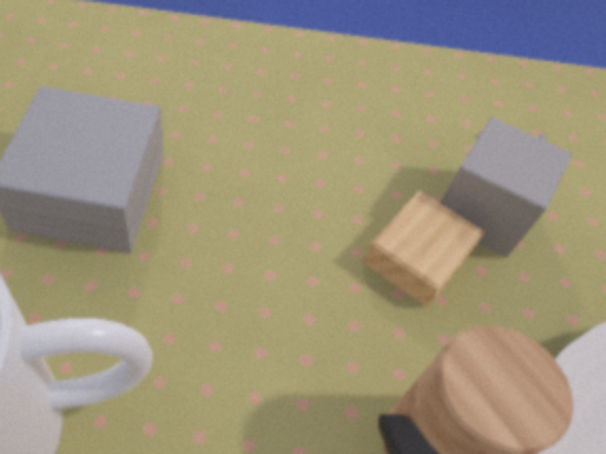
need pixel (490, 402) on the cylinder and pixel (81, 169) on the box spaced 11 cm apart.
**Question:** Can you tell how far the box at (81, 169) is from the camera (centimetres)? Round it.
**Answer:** approx. 24 cm

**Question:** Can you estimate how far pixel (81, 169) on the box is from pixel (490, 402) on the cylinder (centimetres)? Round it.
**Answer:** approx. 18 cm

